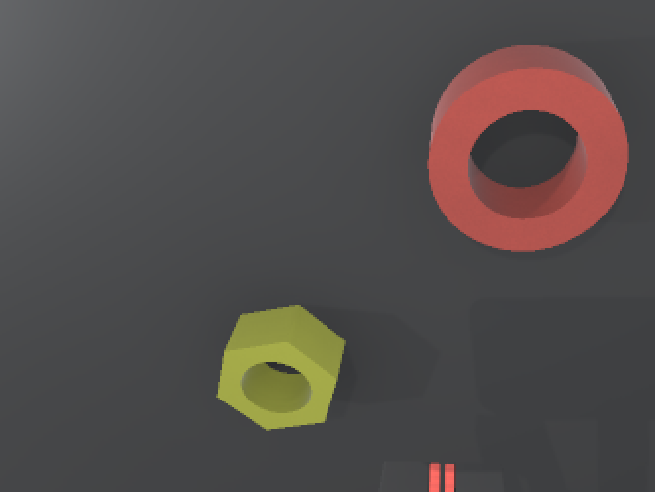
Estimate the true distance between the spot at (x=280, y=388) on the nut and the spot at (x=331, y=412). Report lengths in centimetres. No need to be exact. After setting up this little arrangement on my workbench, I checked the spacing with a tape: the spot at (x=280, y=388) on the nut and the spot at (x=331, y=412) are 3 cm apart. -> 3 cm
